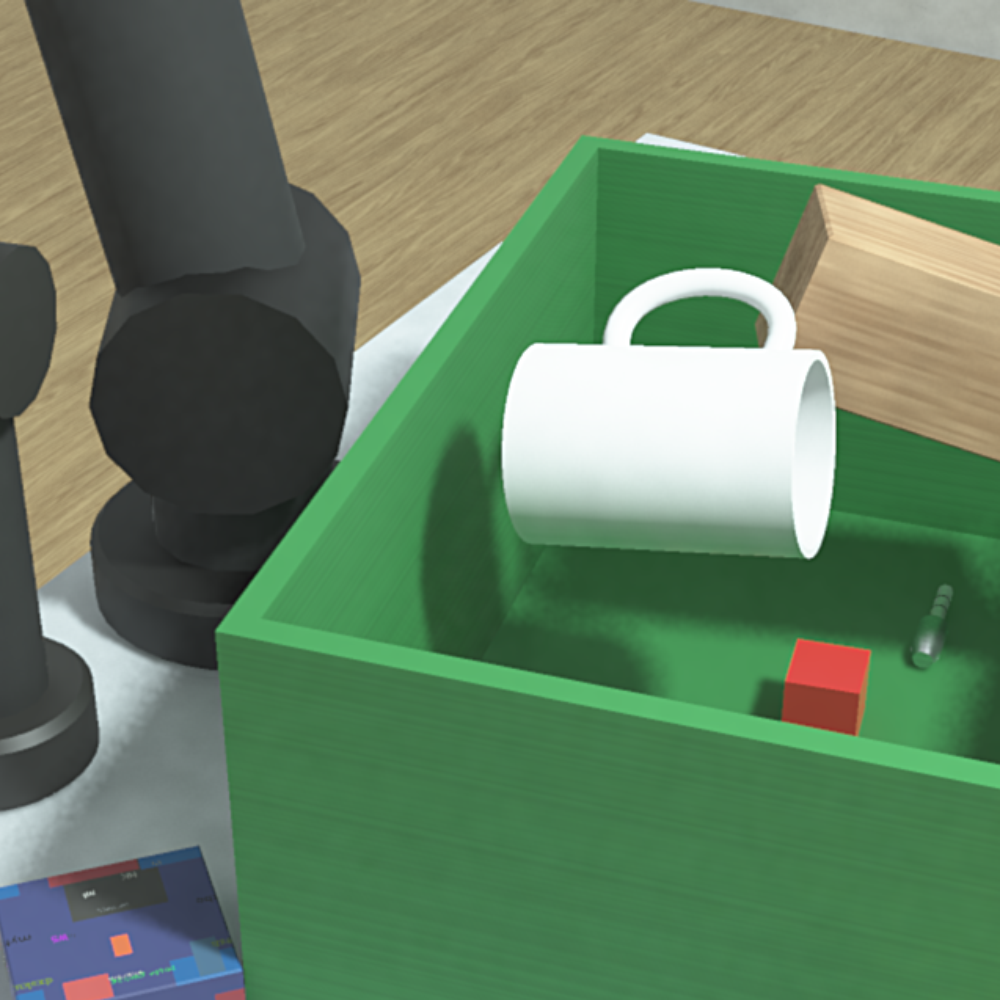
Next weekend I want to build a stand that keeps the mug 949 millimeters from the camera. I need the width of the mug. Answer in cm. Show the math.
Depth ≈ 86.7 cm
Edges: (508, 400), (834, 417)
Size in the image = √((834 - 508)² + (417 - 400)²) = 326 px
Focal length ≈ 2370 px
Actual size = depth · size in the image / focal length = 86.7 · 326 / 2370 = 11.9 cm
